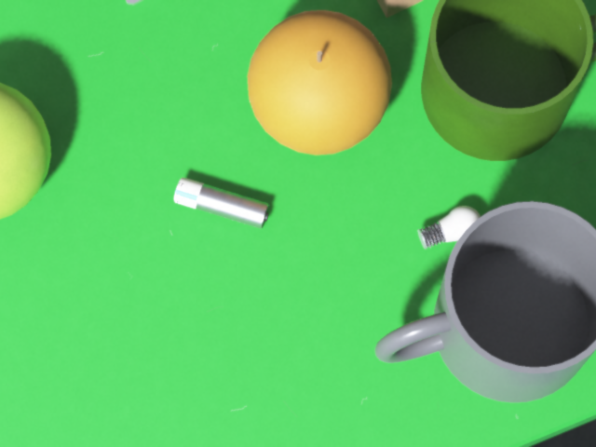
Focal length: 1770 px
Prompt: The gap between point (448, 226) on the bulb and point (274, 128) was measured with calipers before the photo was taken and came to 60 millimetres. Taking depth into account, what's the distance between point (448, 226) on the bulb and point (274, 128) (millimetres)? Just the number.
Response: 60

